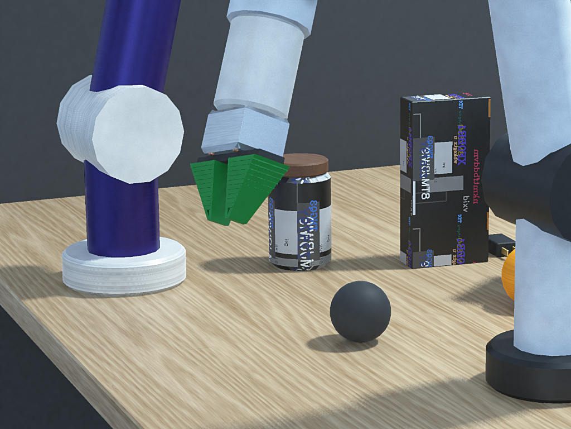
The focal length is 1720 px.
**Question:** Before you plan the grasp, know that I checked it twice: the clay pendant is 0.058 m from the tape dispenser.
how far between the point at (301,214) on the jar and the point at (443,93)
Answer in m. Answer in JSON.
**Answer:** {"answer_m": 0.6}

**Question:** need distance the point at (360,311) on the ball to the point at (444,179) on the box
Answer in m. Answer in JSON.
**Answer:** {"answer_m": 0.3}

